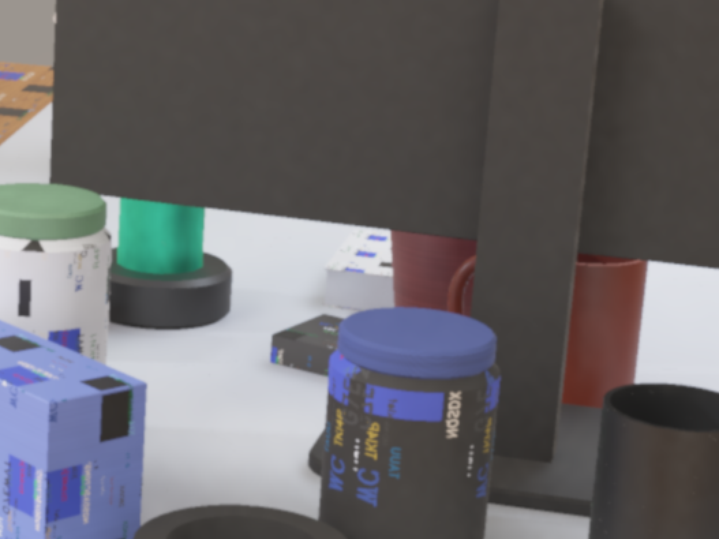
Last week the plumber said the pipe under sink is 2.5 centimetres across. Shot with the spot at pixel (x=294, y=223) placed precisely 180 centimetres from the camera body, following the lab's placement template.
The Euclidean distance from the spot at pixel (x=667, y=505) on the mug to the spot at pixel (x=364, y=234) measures 65.1 centimetres.
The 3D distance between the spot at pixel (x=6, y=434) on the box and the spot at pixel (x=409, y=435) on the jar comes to 20 centimetres.
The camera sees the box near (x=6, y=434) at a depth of 108 centimetres.
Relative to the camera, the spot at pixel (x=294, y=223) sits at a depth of 180 centimetres.
